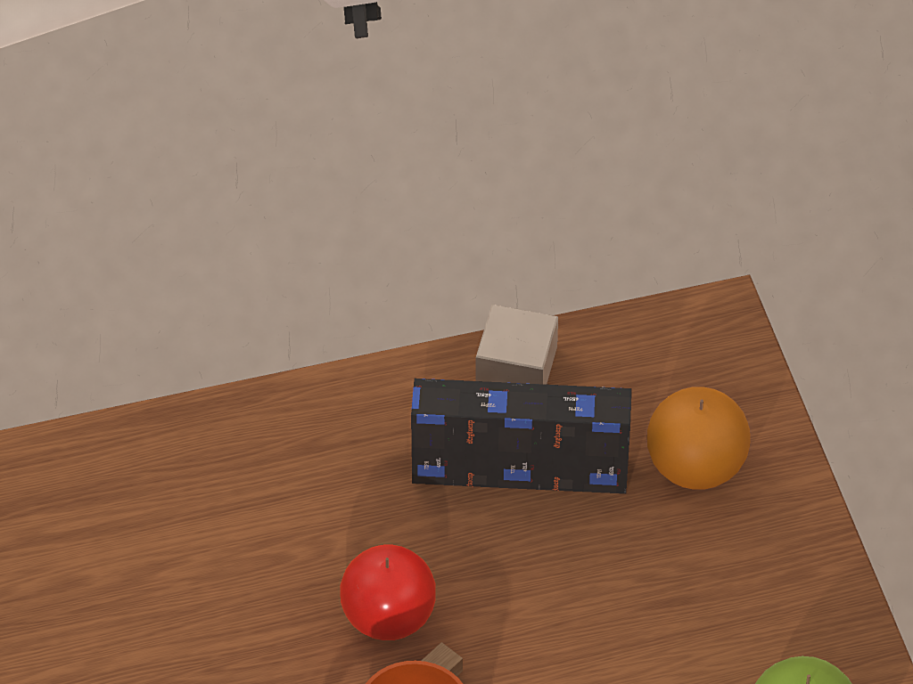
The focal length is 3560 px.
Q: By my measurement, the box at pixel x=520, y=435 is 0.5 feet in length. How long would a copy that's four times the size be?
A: 2 feet
